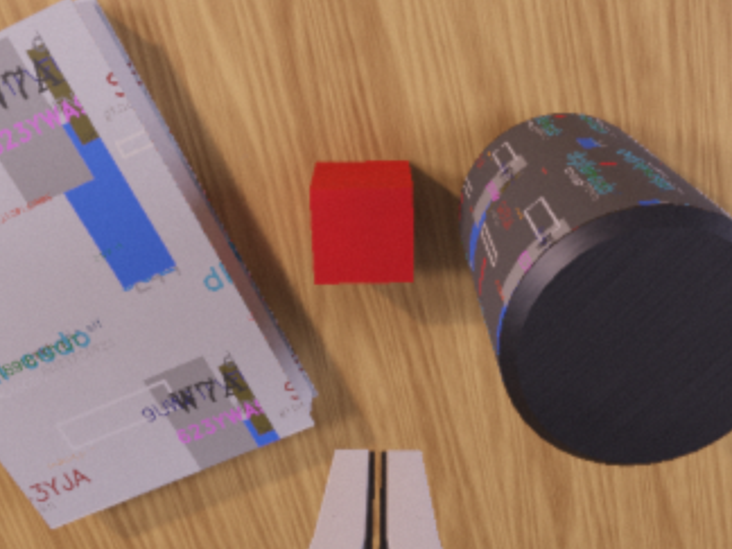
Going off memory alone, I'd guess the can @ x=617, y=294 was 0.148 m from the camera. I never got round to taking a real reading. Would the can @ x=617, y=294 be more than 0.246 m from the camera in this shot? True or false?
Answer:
False.
